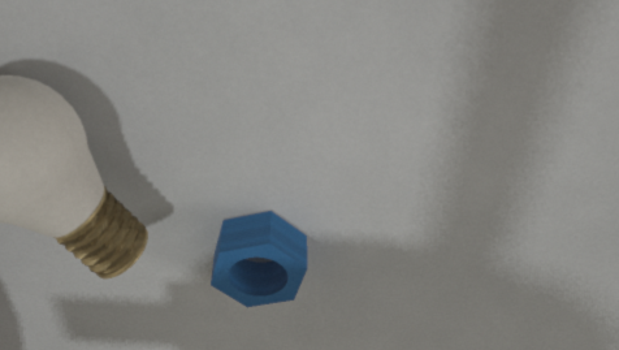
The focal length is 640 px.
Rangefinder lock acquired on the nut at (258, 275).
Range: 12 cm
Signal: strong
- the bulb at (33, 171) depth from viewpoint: 8 cm
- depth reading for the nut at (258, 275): 12 cm
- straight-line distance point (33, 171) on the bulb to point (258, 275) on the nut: 5 cm
